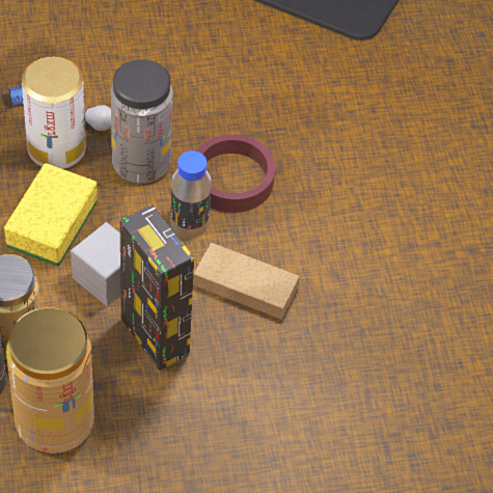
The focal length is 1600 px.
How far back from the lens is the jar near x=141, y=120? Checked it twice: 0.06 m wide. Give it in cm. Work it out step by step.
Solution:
Physical size = 6.0 cm (from the question)
Opposite edges: (111, 121), (171, 121)
Size in the image = 171 − 111 = 60 px
Depth = focal length × physical size / size in the image = 1600 × 6.0 / 60 = 160.0 cm
